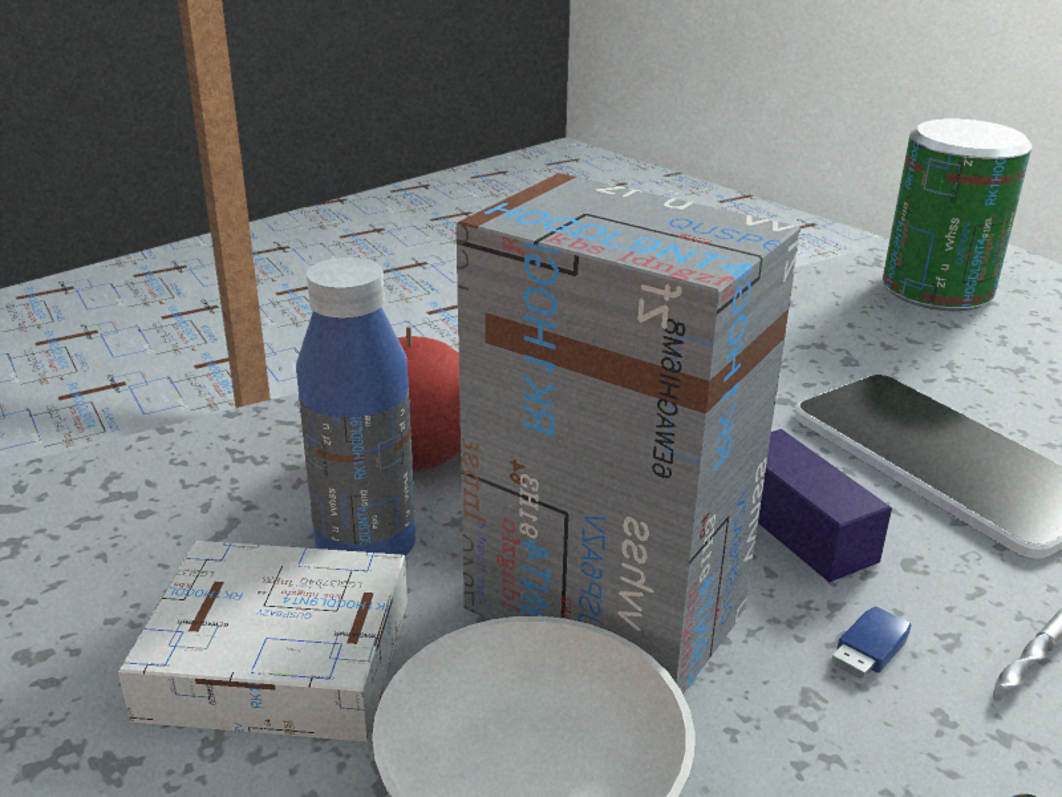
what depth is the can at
Approximately 68.5 cm

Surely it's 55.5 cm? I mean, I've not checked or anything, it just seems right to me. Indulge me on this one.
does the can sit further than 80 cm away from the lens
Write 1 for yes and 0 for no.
0

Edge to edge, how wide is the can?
Approximately 7.2 cm

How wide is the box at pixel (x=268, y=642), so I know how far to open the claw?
Approximately 9.4 cm

